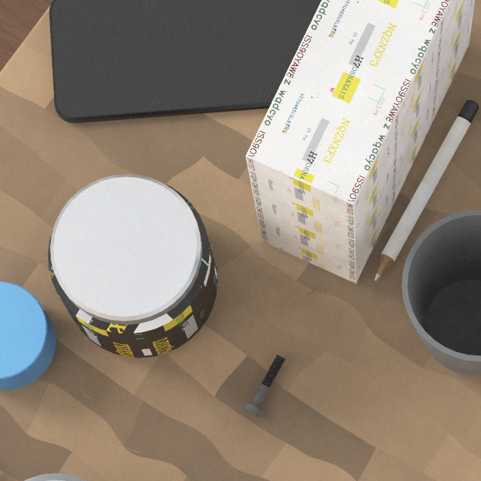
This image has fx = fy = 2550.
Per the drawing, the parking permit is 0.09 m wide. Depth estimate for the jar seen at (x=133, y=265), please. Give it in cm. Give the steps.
Physical size ≈ 8.5 cm
Opposite edges: (62, 301), (205, 230)
Size in pixels = √((205 - 62)² + (301 - 230)²) = 160 px
Depth = focal length · physical size / size in pixels = 2550 · 8.5 / 160 = 135.5 cm
